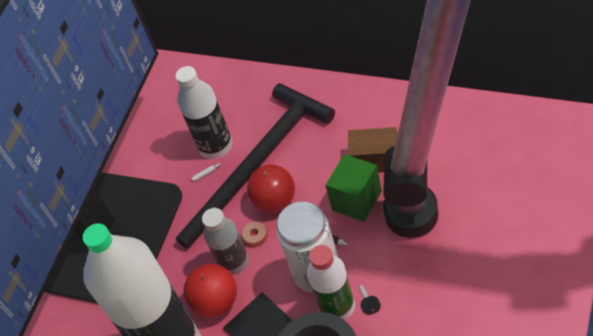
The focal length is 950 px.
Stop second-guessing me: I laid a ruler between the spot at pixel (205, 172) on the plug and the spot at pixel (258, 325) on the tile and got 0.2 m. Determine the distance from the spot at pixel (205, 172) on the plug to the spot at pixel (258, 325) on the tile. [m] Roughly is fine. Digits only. 0.2
